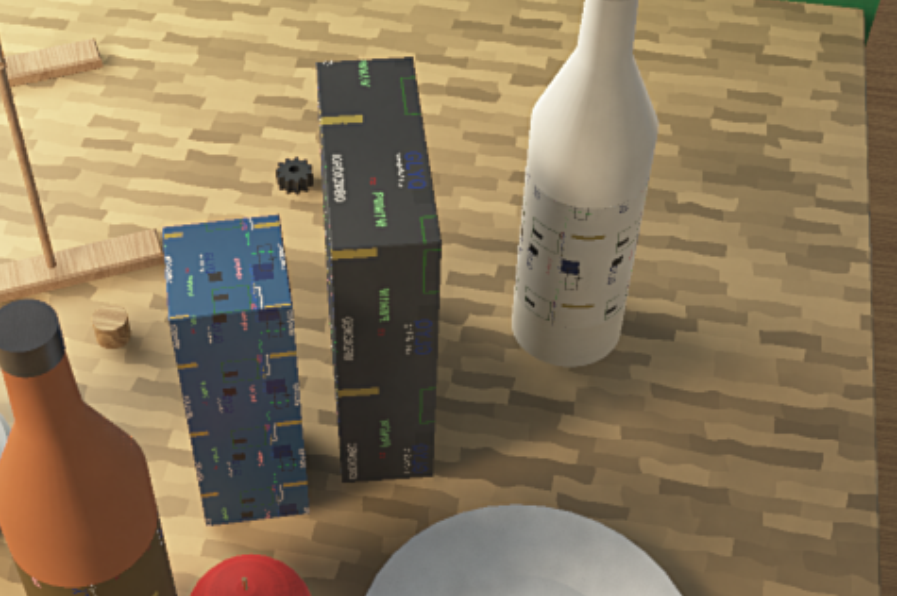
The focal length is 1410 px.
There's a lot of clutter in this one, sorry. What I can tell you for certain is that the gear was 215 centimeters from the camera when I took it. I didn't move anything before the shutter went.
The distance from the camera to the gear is 215 centimeters.
